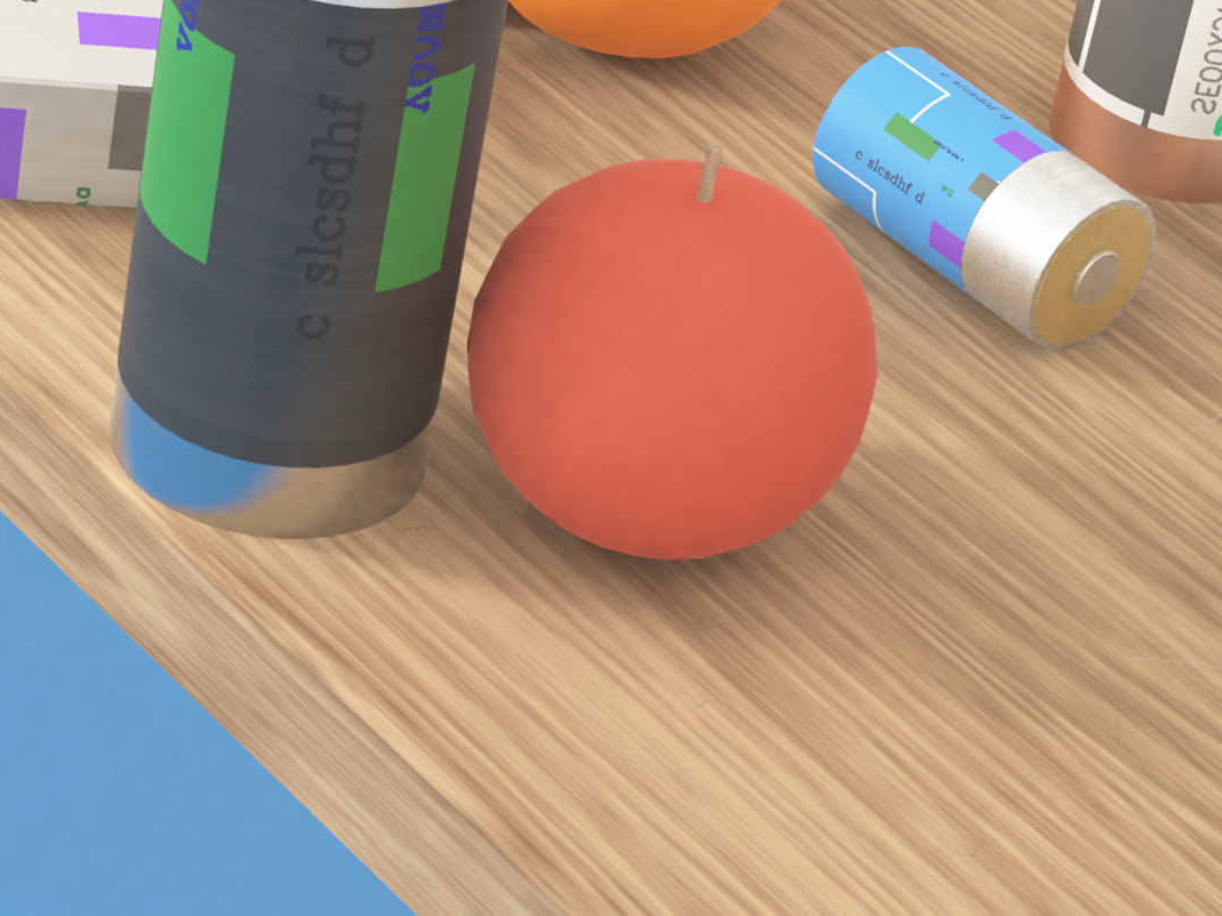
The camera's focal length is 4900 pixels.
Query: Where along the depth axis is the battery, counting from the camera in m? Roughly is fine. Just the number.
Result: 0.92
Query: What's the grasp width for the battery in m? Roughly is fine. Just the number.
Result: 0.03
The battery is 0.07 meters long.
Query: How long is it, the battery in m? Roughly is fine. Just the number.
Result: 0.07
